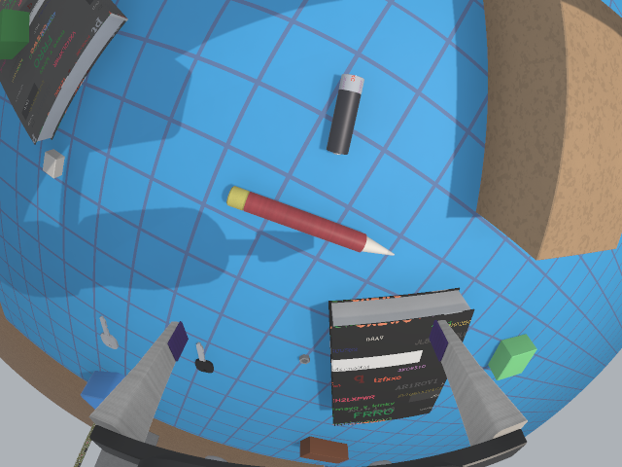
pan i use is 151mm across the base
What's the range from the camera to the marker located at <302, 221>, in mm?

184mm

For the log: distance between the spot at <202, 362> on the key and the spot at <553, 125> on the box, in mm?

360mm

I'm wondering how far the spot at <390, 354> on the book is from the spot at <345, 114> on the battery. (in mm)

192mm

